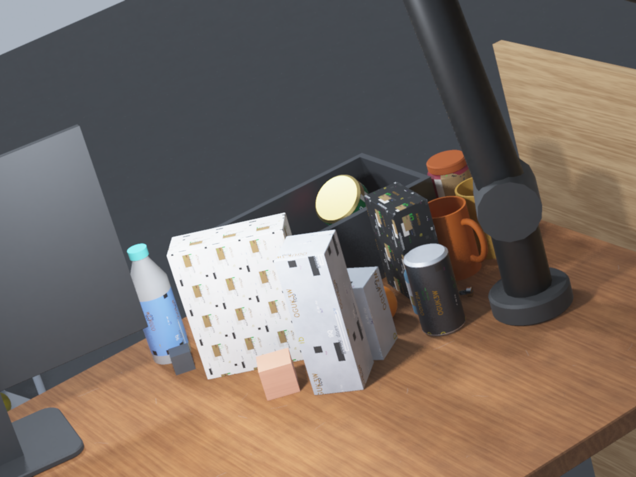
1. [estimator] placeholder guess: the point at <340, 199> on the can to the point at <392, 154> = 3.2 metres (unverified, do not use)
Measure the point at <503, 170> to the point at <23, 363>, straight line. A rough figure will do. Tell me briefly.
0.7 metres
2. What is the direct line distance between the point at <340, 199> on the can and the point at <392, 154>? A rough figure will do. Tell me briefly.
Estimated: 2.4 metres.
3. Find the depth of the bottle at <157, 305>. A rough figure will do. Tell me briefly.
Roughly 2.8 metres from the viewpoint.
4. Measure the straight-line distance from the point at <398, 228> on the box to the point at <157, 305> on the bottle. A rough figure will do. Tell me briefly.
roughly 0.4 metres
